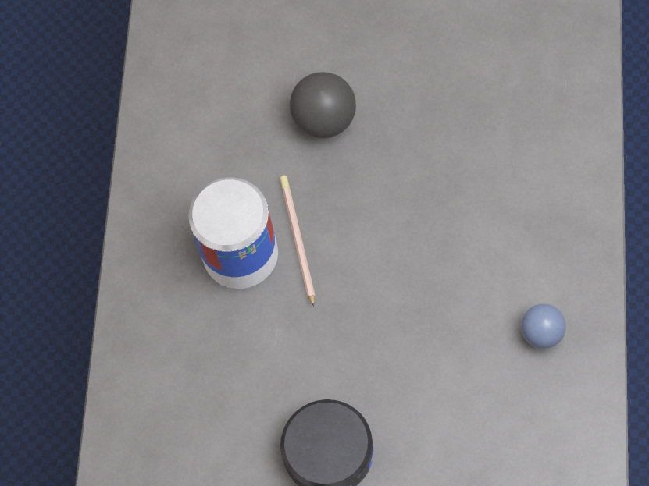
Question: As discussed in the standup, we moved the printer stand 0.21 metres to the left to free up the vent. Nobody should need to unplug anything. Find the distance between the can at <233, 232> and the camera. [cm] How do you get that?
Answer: True span ≈ 7.1 cm
Edges: (197, 245), (270, 221)
Span in pixels = sqrt((270 - 197)^2 + (245 - 221)^2) = 77 px
Focal length ≈ 1740 px
Depth = focal length * true span / span in pixels = 1740 * 7.1 / 77 = 160.4 cm
